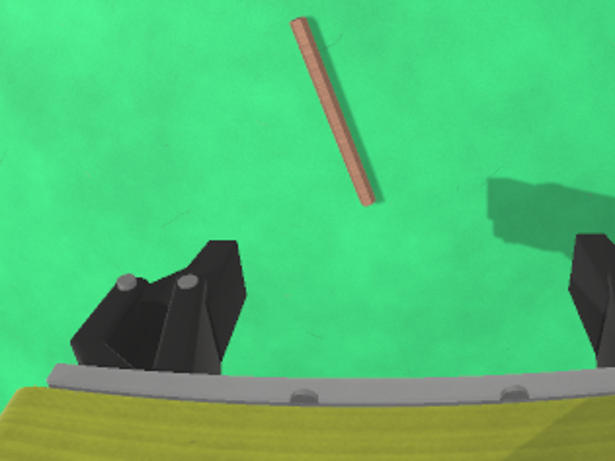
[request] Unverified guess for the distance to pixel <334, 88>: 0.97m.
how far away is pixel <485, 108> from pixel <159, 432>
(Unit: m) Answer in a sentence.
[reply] In the real scene, pixel <159, 432> and pixel <485, 108> are separated by 0.17m, point to point.
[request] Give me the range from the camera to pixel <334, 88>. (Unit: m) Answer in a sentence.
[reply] Relative to the camera, pixel <334, 88> sits at a depth of 0.21m.
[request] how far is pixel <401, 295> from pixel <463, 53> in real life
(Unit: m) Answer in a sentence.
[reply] The direct distance between pixel <463, 53> and pixel <401, 295> works out to 0.11m.
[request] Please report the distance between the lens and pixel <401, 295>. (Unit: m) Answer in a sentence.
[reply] Measured from the camera, pixel <401, 295> is 0.26m away.
